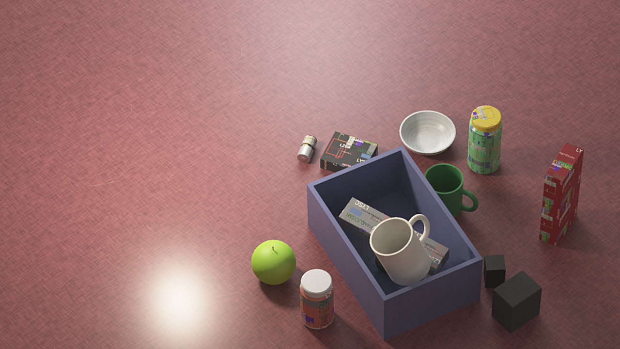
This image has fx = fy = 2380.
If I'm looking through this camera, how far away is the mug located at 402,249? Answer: About 4.17 m
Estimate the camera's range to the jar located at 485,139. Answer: About 4.44 m
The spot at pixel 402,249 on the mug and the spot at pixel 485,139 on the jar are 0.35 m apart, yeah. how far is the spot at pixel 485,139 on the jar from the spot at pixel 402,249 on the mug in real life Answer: 0.35 m
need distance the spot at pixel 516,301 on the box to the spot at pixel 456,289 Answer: About 0.11 m
